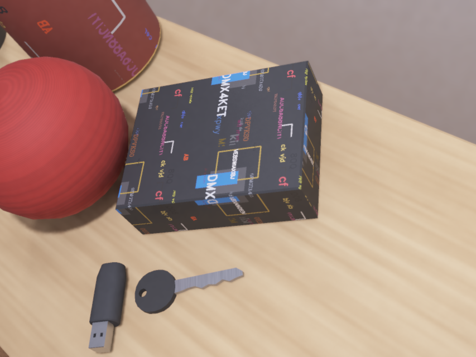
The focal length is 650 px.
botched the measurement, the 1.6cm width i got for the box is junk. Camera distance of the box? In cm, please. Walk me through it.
Real size ~ 9.3 cm
Opposite edges: (127, 156), (320, 138)
Size in pixels = sqrt((320 - 127)**2 + (156 - 138)**2) = 194 px
Depth = focal length * real size / size in pixels = 650 * 9.3 / 194 = 31.2 cm
